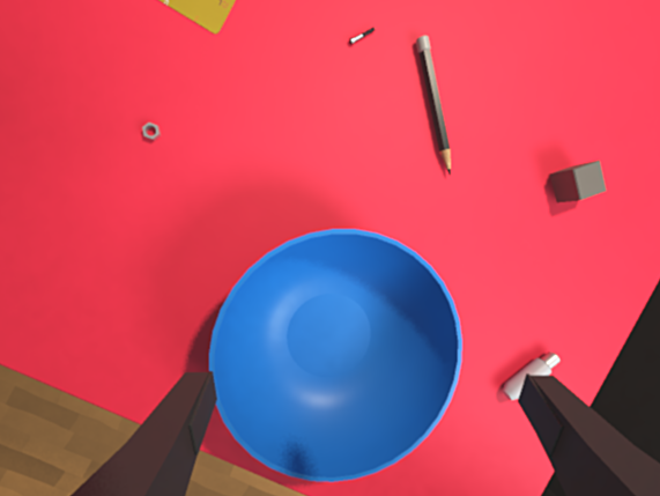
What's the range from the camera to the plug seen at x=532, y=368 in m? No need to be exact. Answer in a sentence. The plug seen at x=532, y=368 sits about 0.31 meters away.
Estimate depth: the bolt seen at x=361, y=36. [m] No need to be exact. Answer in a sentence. I'd say 0.28 meters.
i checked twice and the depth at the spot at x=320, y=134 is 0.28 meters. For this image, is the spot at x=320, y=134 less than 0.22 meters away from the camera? no
